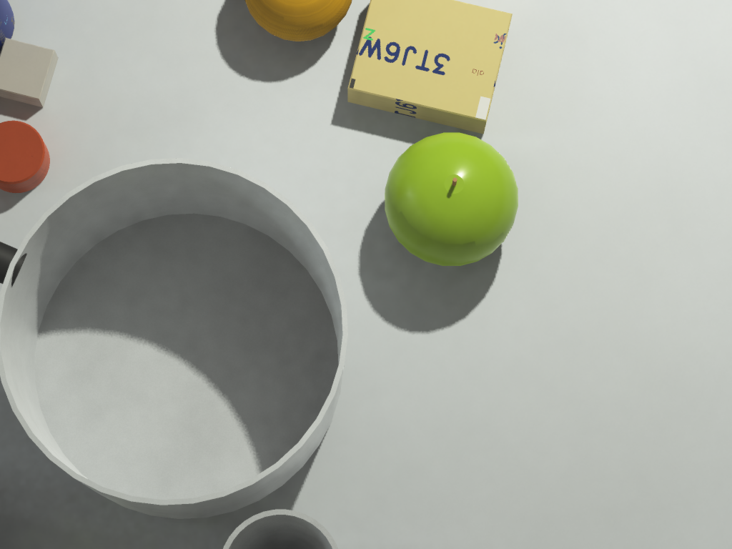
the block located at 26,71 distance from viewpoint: 1320 mm
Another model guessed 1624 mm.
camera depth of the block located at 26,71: 1320 mm
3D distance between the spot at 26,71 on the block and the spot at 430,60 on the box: 255 mm
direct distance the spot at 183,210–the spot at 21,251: 141 mm
